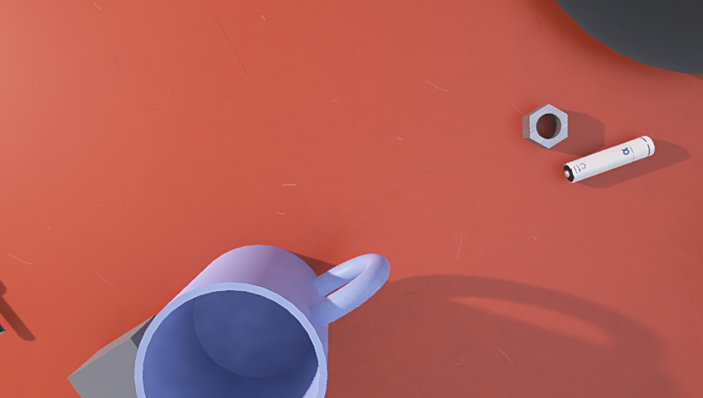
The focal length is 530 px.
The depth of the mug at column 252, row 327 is 27.8 cm.
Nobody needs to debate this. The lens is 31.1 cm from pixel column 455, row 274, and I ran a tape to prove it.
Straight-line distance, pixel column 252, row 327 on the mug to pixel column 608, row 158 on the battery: 22.2 cm.
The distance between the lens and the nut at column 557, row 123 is 29.8 cm.
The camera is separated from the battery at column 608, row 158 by 29.7 cm.
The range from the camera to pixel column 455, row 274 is 31.1 cm.
